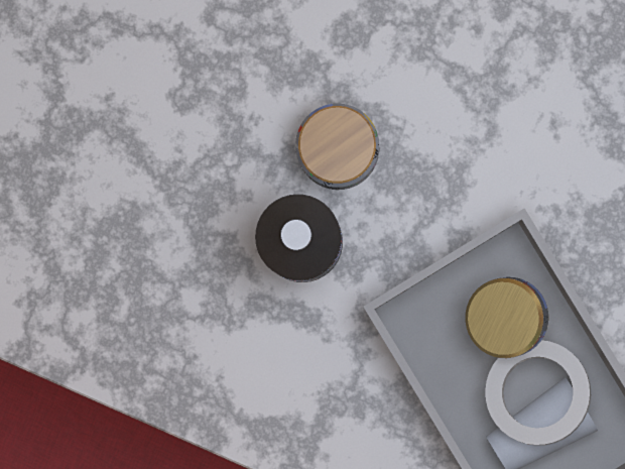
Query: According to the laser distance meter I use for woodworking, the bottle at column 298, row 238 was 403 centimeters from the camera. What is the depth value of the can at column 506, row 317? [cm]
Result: 421 cm
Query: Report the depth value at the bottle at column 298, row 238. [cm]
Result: 403 cm
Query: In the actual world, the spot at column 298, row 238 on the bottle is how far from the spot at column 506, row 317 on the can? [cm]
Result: 30 cm
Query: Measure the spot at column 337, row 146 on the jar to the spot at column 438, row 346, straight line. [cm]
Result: 26 cm
